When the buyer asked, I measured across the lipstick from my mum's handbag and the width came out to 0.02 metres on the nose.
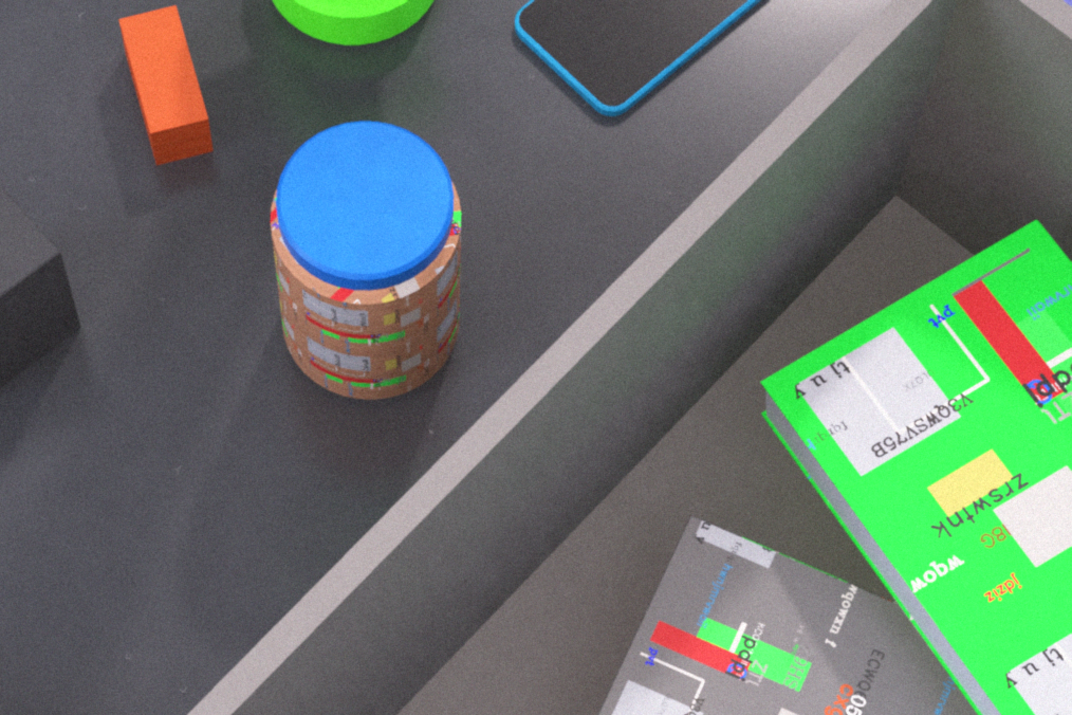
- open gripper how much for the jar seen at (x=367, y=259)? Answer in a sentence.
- For the jar seen at (x=367, y=259), the width is 0.08 metres.
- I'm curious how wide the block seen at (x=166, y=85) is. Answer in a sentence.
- In reality, the block seen at (x=166, y=85) is 0.03 metres wide.
